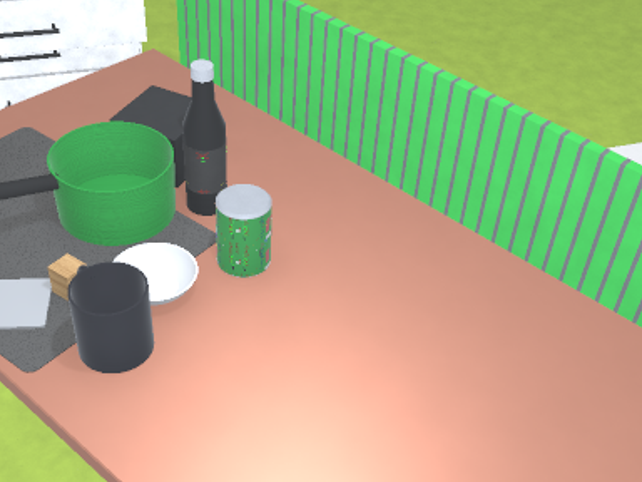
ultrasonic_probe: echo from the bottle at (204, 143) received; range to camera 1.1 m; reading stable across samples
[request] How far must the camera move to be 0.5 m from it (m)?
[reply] 0.6
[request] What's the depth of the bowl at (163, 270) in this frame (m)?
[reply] 1.081
